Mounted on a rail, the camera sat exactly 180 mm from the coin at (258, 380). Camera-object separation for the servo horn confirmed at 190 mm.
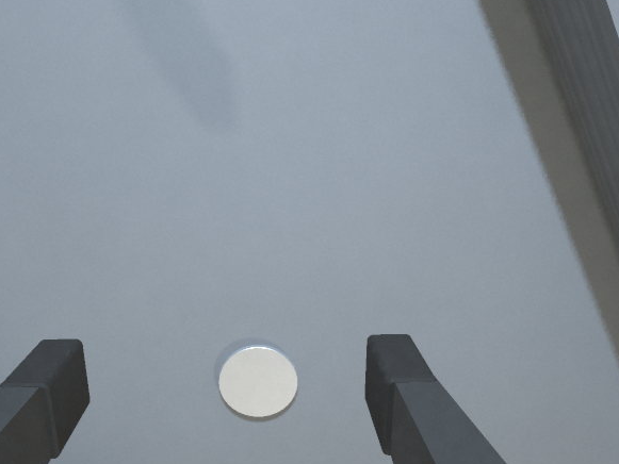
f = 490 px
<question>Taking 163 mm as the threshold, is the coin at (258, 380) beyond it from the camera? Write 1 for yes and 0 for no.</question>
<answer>1</answer>
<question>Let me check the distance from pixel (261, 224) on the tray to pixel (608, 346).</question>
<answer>Straight line: 135 mm.</answer>
